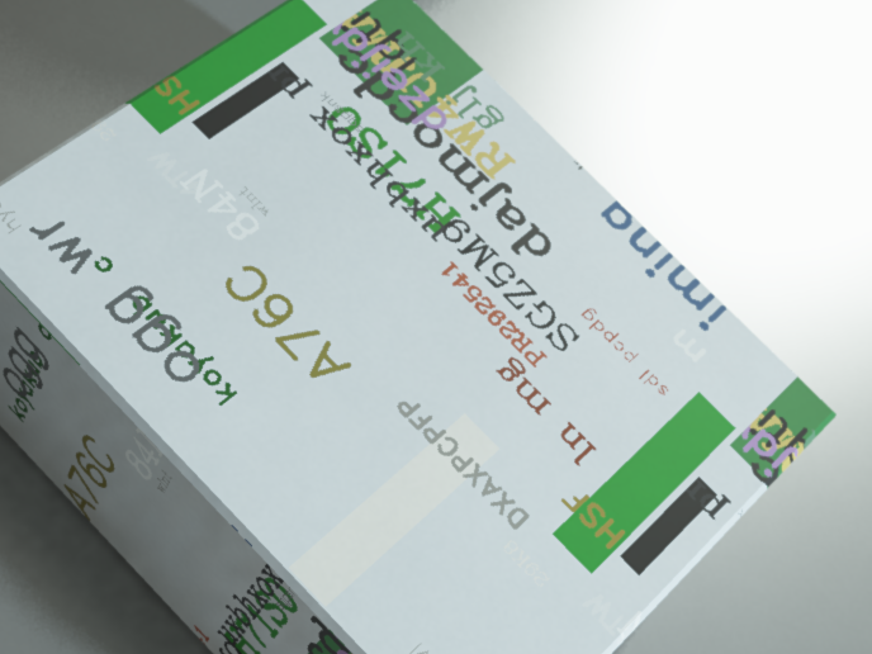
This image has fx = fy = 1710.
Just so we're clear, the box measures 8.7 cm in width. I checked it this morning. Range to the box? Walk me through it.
Physical size: about 8.7 cm, as given
Edges: (103, 118), (624, 639)
Size in the image = sqrt((624 - 103)^2 + (639 - 118)^2) = 737 px
Distance = focal length * physical size / size in the image = 1710 * 8.7 / 737 = 20.2 cm
